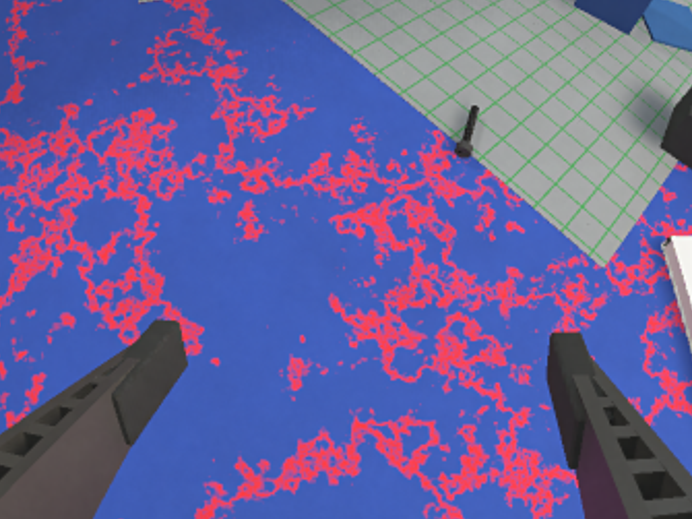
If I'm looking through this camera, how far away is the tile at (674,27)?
505 millimeters
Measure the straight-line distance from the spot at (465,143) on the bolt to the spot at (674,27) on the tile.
321 millimeters
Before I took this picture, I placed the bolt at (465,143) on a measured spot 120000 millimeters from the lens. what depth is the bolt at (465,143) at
About 377 millimeters, going by the photo. Is 120000 millimeters a typo?
